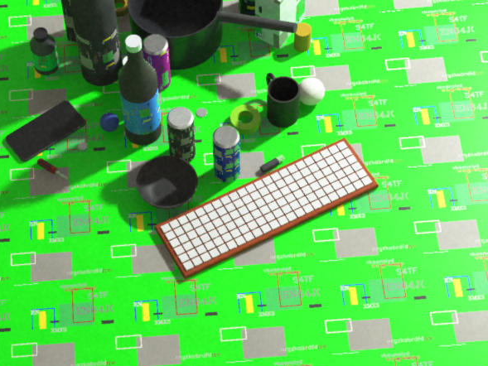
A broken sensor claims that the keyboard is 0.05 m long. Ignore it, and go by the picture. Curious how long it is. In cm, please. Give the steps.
Distance from the camera ≈ 287.4 cm
Edges: (169, 253), (361, 161)
Span in the image = √((361 − 169)² + (253 − 161)²) = 213 px
Focal length ≈ 1460 px
True span = distance from the camera × span in the image ÷ focal length = 287.4 × 213 ÷ 1460 = 41.9 cm
